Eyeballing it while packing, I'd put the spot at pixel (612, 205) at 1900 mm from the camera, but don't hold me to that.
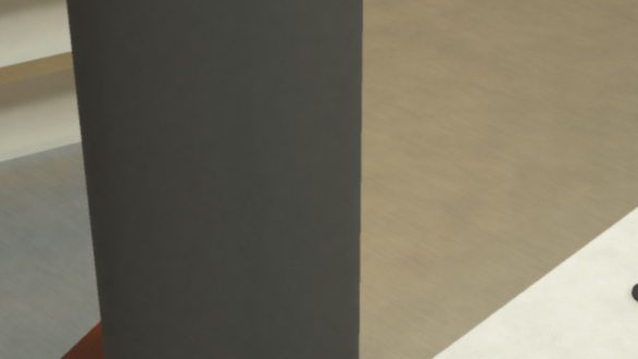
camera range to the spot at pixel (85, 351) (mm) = 410
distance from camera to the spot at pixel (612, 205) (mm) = 2016
